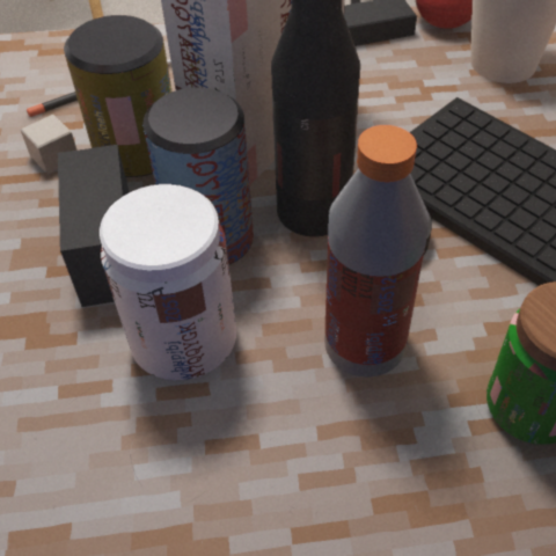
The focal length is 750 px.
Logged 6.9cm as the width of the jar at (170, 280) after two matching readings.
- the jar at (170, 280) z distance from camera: 41.9cm.
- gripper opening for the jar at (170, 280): 6.9cm.
